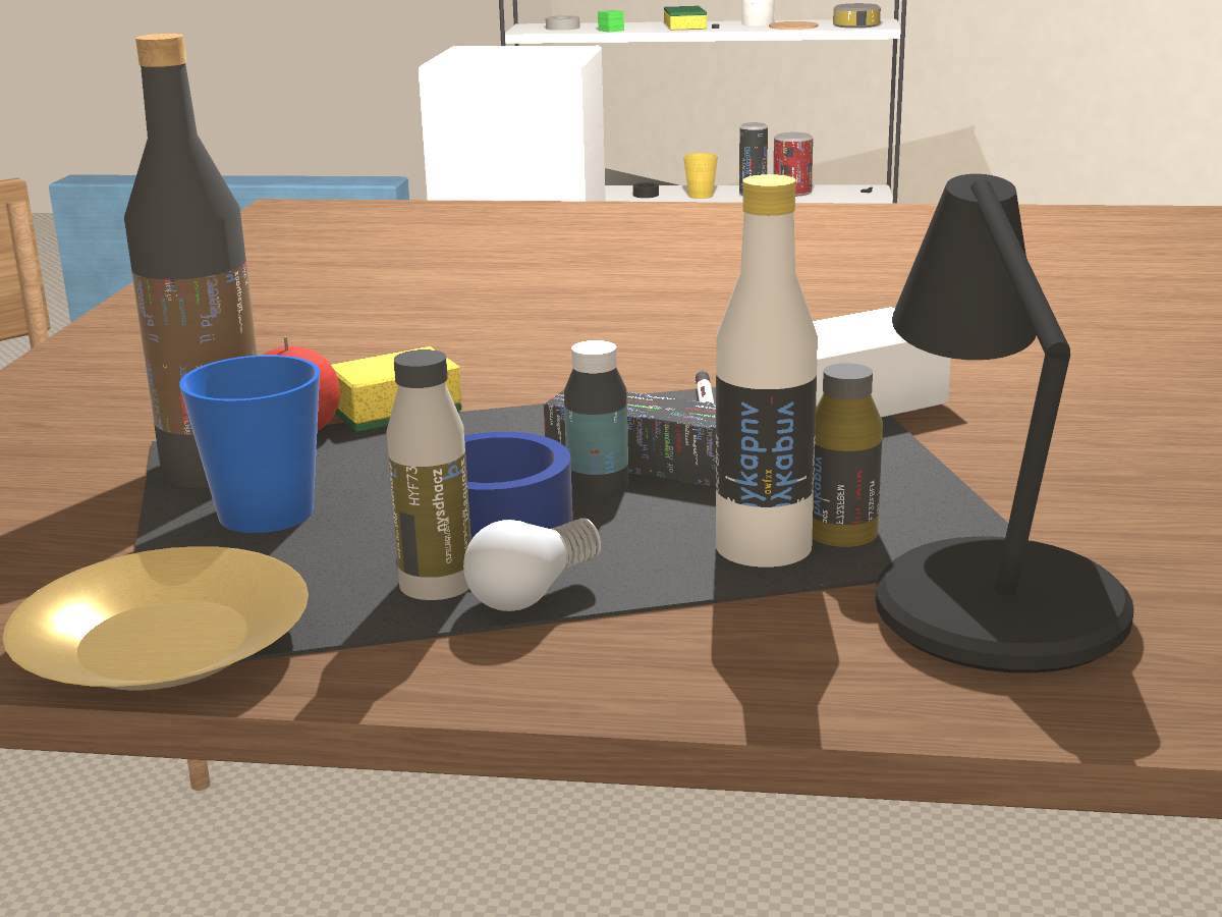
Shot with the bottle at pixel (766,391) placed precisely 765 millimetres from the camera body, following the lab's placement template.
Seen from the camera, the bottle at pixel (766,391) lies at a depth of 765 millimetres.
